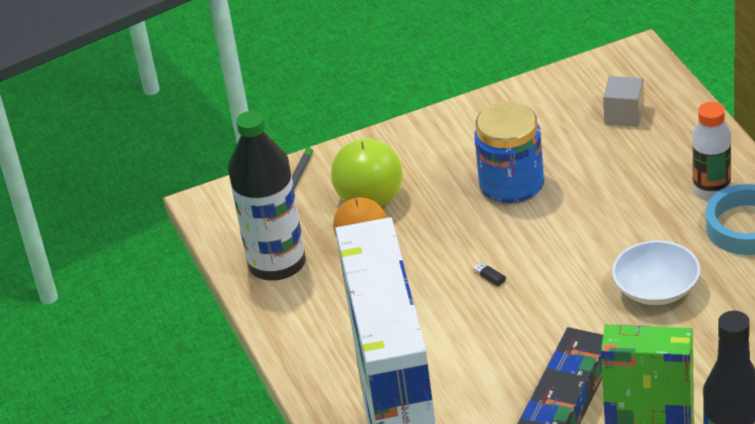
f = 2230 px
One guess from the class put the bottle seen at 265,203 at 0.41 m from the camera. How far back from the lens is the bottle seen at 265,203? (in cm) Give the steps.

Physical span ≈ 6.8 cm
Edges: (234, 201), (293, 189)
Span in the image = √((293 − 234)² + (201 − 189)²) = 60 px
Distance from the camera = focal length × physical span / span in the image = 2230 × 6.8 / 60 = 252.7 cm
